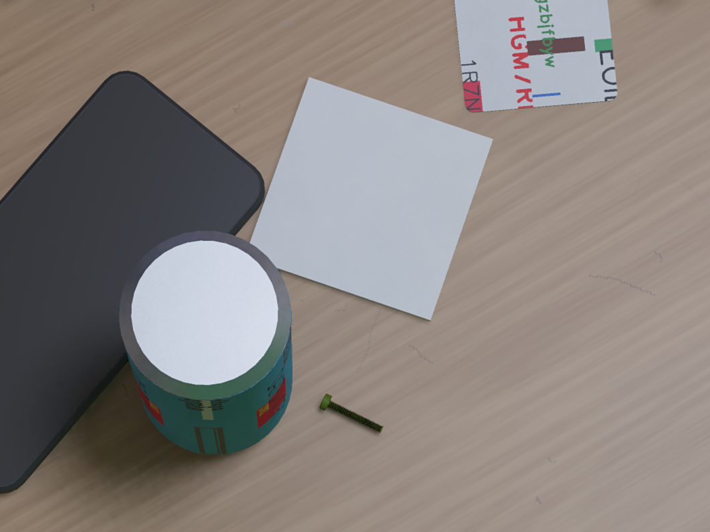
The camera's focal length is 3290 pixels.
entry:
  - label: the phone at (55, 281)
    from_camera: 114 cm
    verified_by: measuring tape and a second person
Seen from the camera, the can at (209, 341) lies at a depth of 101 cm.
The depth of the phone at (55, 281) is 114 cm.
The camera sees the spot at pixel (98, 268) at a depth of 114 cm.
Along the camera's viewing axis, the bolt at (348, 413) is 114 cm out.
